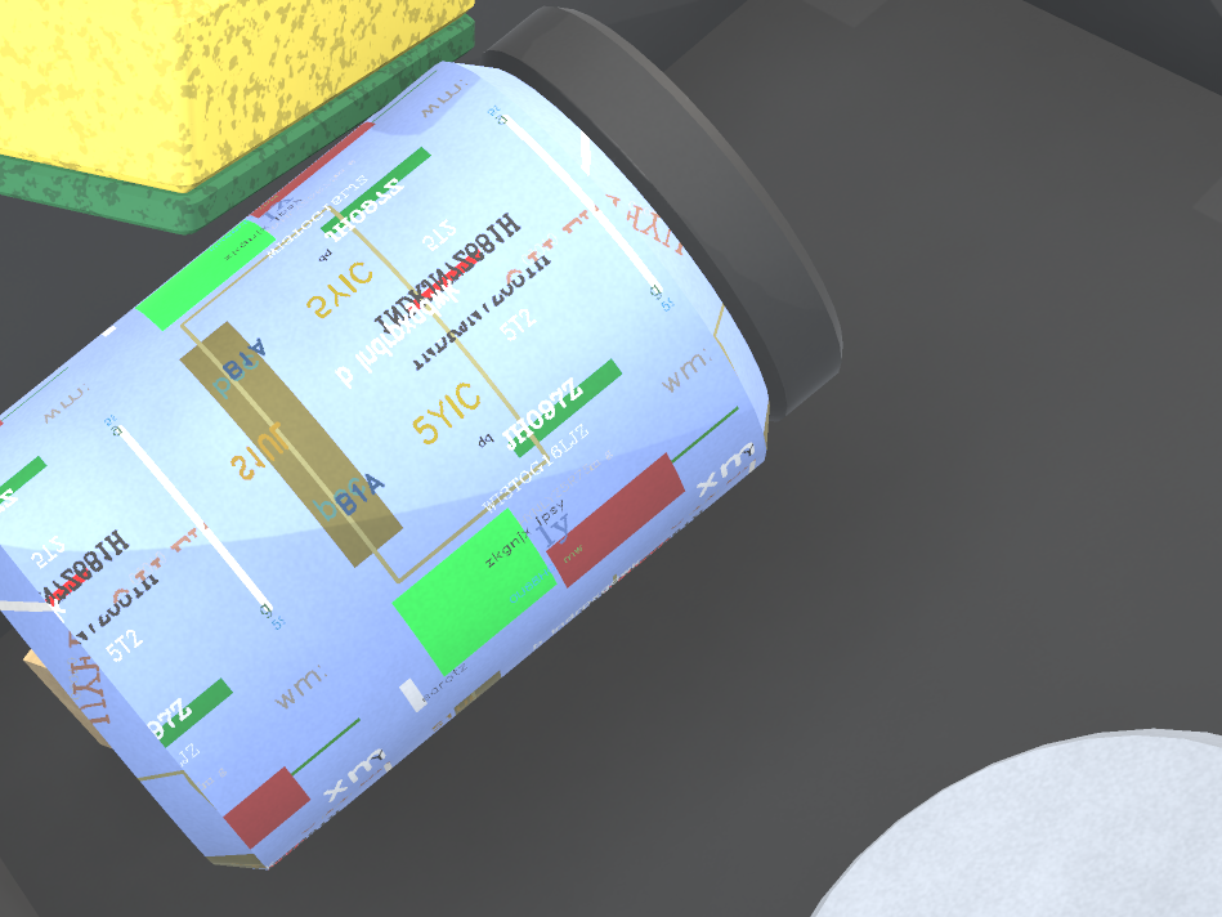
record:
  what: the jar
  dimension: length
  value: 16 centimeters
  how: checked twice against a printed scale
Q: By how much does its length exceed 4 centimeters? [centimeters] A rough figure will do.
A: 12
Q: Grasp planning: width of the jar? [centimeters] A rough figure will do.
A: 10
